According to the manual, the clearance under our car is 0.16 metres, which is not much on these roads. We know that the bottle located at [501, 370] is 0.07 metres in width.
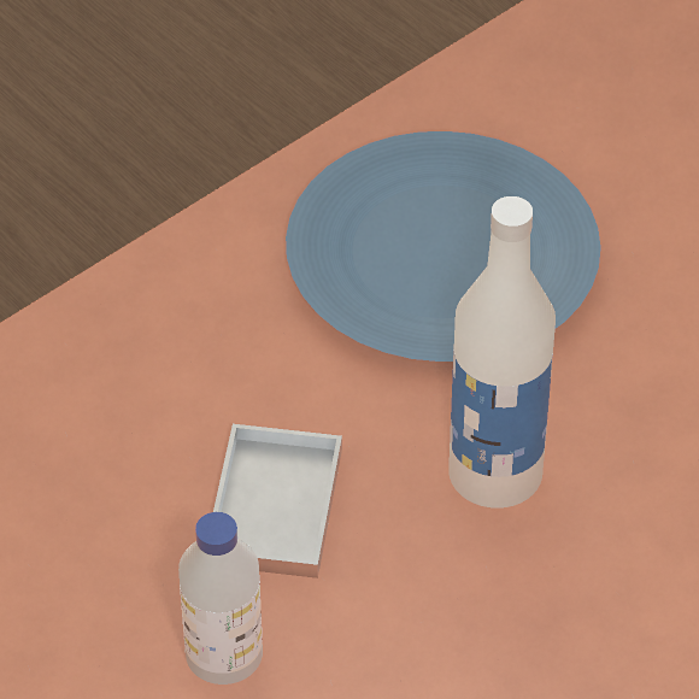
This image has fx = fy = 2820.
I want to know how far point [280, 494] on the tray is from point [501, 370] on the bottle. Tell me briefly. Straight line: 0.22 metres.
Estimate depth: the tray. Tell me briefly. 2.11 metres from the camera.
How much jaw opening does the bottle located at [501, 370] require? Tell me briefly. From what you told me, 0.07 metres.
